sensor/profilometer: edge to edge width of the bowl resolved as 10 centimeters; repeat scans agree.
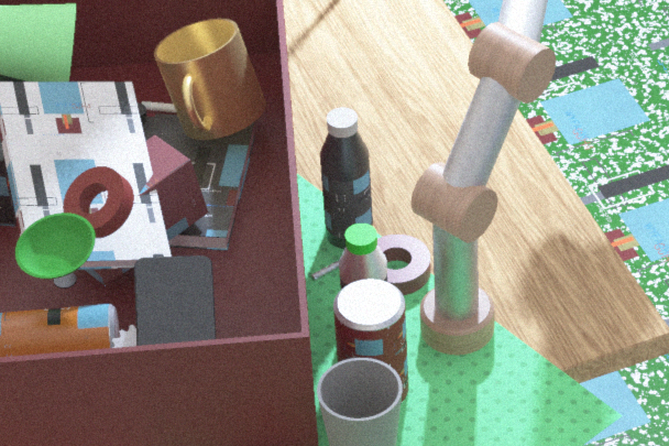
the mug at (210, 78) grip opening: 12 centimeters.
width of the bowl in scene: 10 centimeters.
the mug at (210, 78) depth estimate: 331 centimeters.
